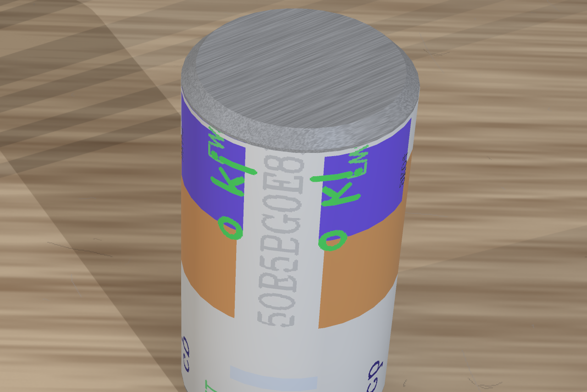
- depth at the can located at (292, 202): 0.407 metres.
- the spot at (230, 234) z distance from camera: 0.42 metres.
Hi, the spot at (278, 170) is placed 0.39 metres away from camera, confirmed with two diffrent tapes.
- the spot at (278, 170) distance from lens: 0.39 metres.
